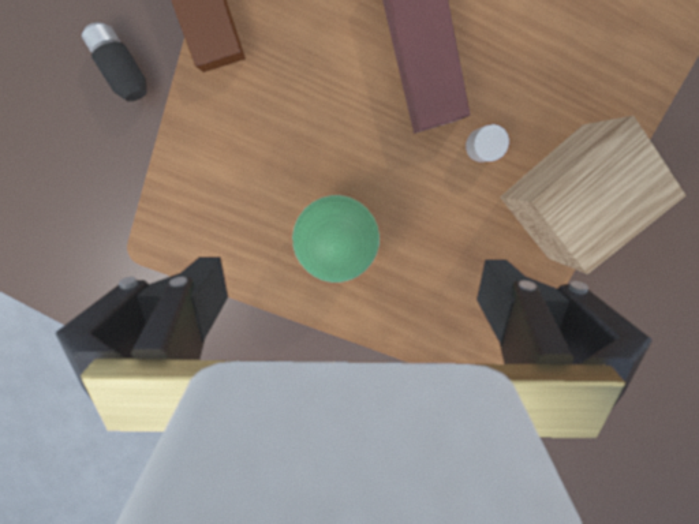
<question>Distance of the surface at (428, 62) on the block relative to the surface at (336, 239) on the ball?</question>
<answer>12.3 cm</answer>
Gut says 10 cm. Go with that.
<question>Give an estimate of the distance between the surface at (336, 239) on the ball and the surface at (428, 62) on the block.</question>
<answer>12.3 cm</answer>
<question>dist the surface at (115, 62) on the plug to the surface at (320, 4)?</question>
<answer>12.9 cm</answer>
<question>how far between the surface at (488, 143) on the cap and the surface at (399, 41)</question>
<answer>8.5 cm</answer>
